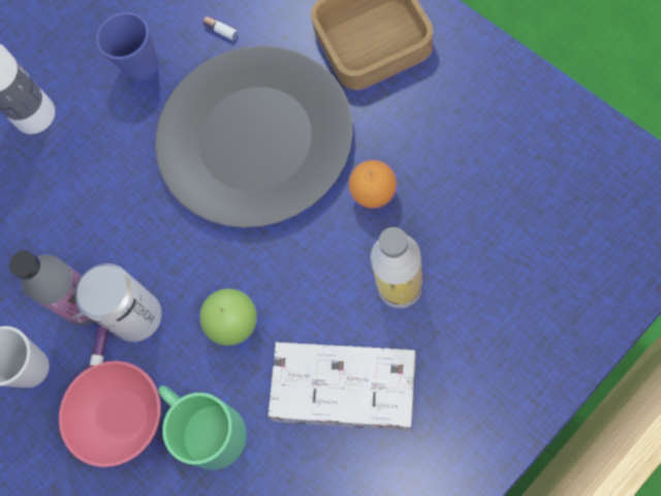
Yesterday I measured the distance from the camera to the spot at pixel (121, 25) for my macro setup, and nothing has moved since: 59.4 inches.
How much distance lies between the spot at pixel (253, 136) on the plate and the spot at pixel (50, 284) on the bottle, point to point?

17.1 inches

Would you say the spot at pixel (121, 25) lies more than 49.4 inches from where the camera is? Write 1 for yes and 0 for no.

1

